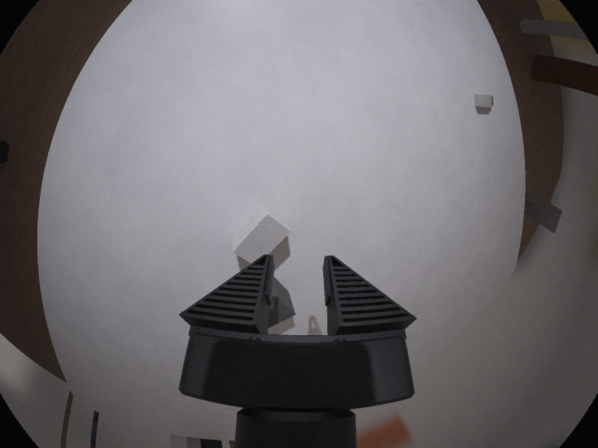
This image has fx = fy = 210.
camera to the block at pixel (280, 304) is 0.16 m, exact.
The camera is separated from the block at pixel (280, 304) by 0.16 m.
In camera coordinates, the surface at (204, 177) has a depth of 0.13 m.
